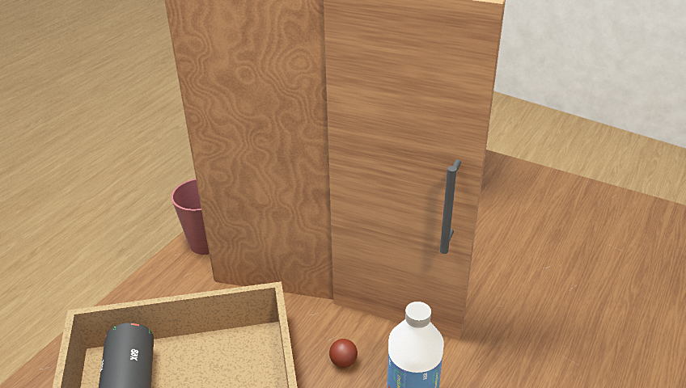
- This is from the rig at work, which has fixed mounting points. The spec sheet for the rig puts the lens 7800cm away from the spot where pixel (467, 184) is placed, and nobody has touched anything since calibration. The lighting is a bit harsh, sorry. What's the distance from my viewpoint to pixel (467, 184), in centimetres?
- About 83.5cm, going by the photo. Is 7800cm a typo?
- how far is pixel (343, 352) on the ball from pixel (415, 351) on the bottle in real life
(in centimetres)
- Approx. 15.6cm
